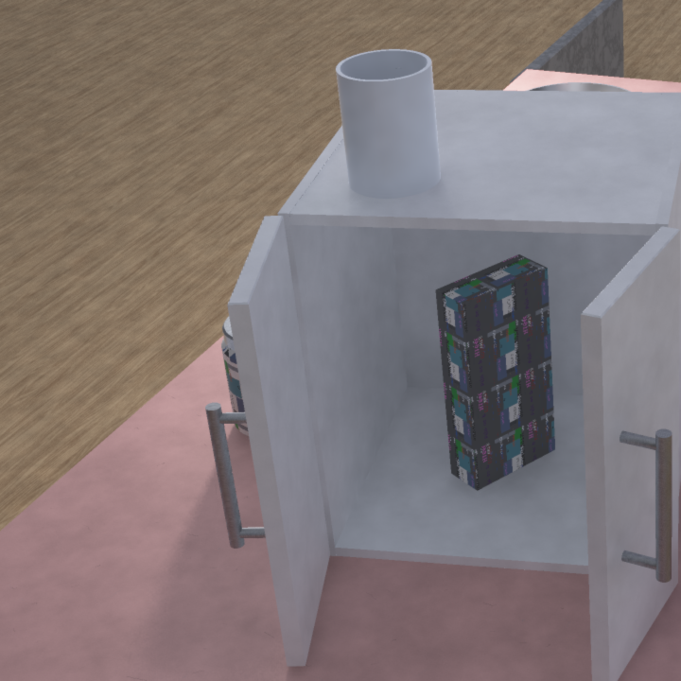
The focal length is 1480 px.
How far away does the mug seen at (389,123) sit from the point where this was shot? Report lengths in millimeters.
~1063mm
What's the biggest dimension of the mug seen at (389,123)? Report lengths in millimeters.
~114mm
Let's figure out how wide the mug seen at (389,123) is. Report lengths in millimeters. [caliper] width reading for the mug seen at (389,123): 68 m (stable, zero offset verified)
68 m can't be right. It looks like about 68mm.
